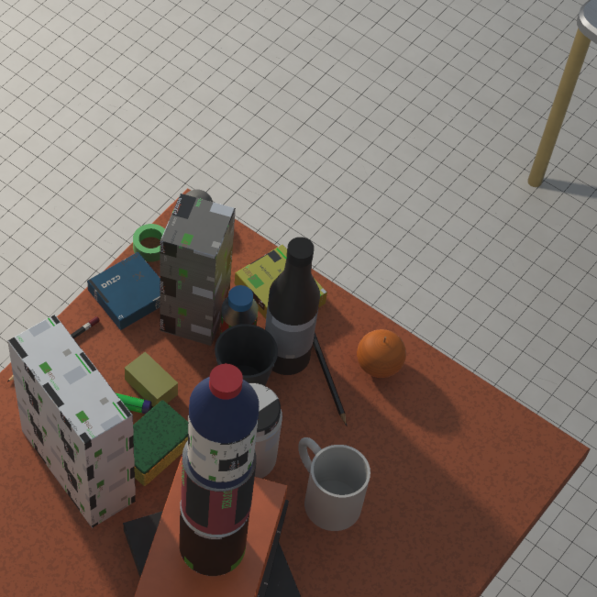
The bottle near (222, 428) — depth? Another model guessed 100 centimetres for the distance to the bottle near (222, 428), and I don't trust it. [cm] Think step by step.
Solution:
Physical size ≈ 6.3 cm
Opposite edges: (188, 424), (256, 427)
Size in pixels = √((256 - 188)² + (427 - 424)²) = 68 px
Focal length ≈ 1530 px
Depth = focal length · physical size / size in pixels = 1530 · 6.3 / 68 = 141.8 cm
